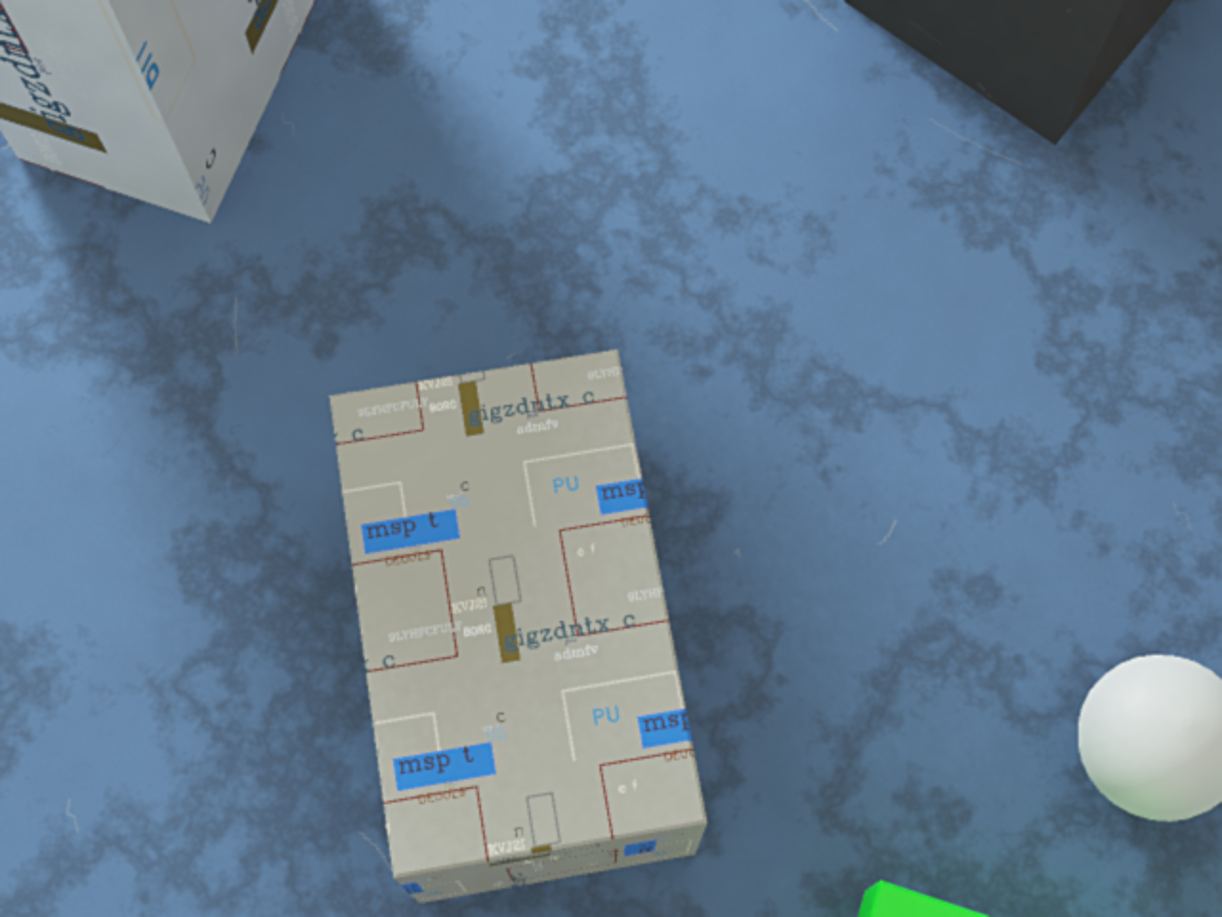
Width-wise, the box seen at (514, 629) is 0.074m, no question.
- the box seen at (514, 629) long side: 0.131m.
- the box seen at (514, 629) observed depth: 0.446m.
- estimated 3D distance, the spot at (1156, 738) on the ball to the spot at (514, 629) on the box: 0.165m.
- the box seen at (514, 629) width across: 0.074m.
